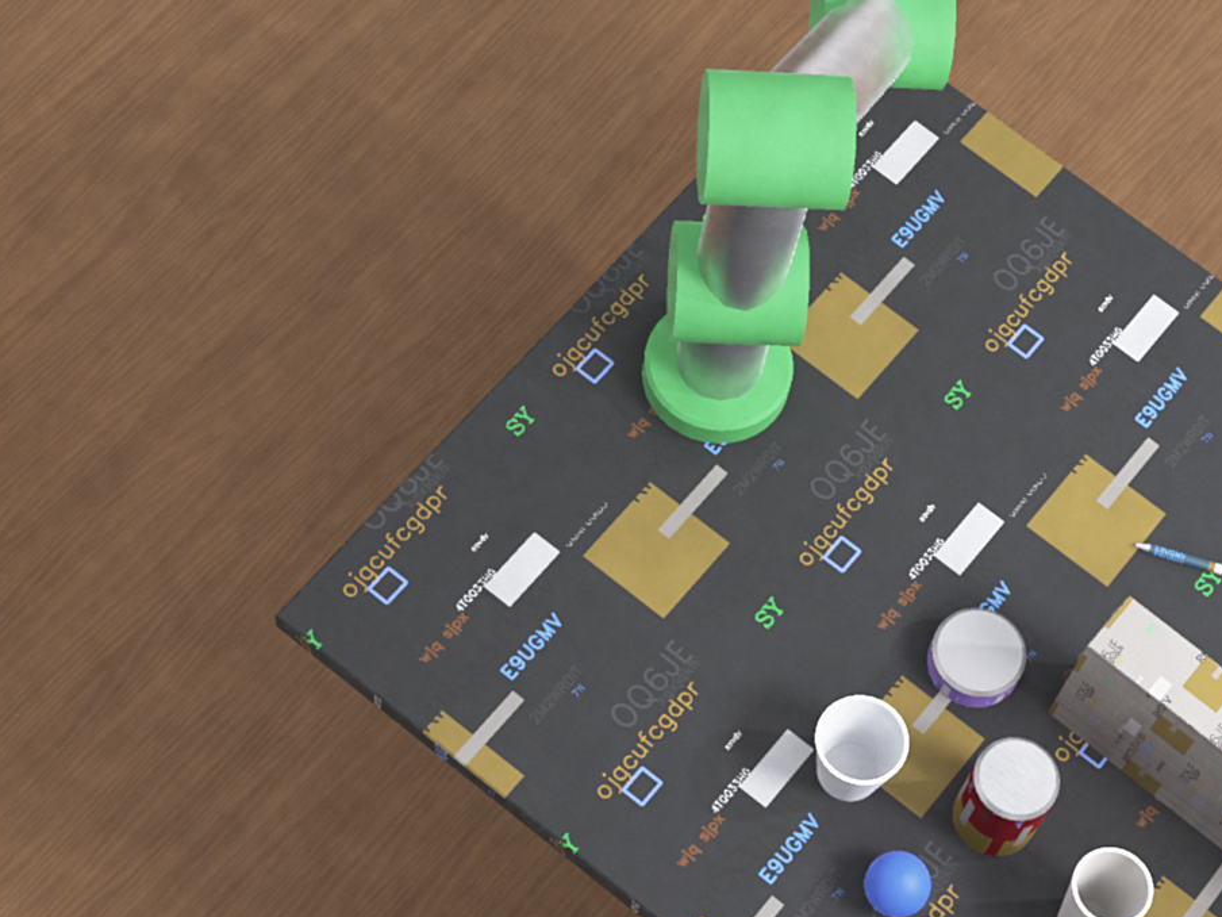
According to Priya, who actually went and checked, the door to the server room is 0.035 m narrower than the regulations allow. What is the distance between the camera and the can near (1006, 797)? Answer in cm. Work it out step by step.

Physical size ≈ 7.1 cm
Opposite edges: (969, 773), (1040, 820)
Size in pixels = √((1040 - 969)² + (820 - 773)²) = 85 px
Focal length ≈ 2890 px
Distance = focal length × physical size / size in pixels = 2890 × 7.1 / 85 = 241.4 cm
